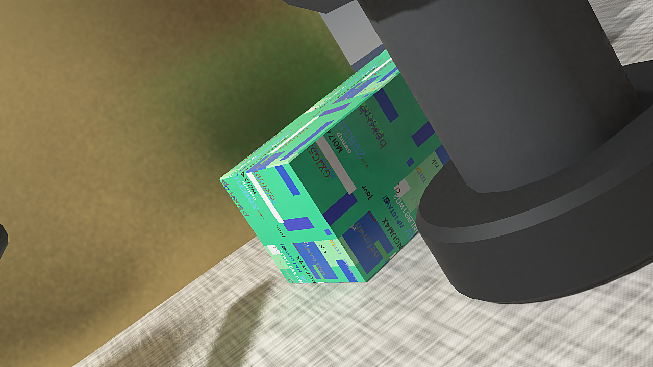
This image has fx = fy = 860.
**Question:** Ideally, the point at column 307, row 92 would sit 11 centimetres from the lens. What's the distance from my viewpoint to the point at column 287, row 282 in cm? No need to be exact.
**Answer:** about 48 centimetres

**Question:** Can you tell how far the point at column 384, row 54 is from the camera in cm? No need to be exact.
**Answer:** about 51 centimetres

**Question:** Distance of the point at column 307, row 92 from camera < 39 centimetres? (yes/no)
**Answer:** no

